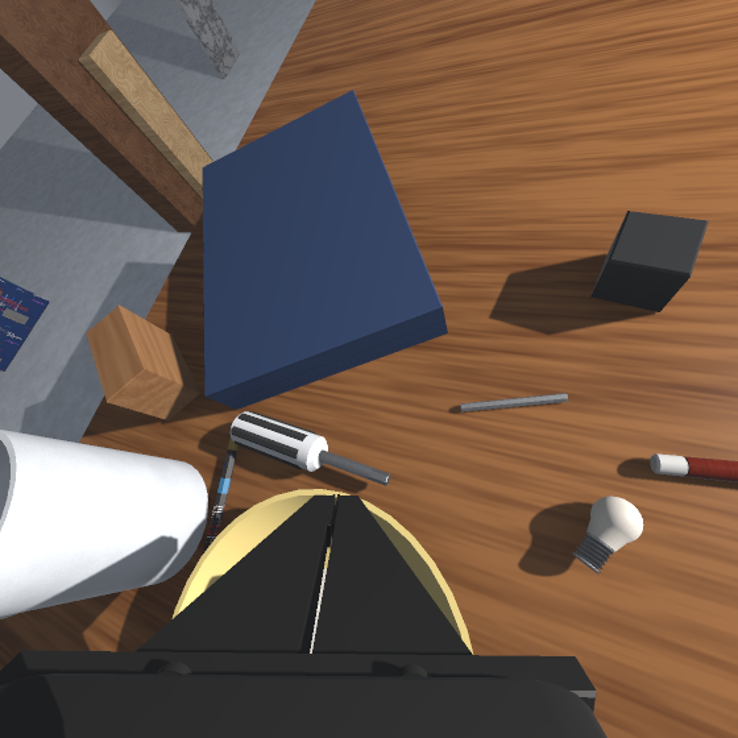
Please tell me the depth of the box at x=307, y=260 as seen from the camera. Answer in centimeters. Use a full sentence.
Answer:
The box at x=307, y=260 sits 24.2 cm from the camera.
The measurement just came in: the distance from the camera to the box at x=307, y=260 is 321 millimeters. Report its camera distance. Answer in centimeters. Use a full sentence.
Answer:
The depth of the box at x=307, y=260 is 32.1 cm.
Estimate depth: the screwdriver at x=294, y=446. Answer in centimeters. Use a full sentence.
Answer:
Relative to the camera, the screwdriver at x=294, y=446 sits at a depth of 26.9 cm.
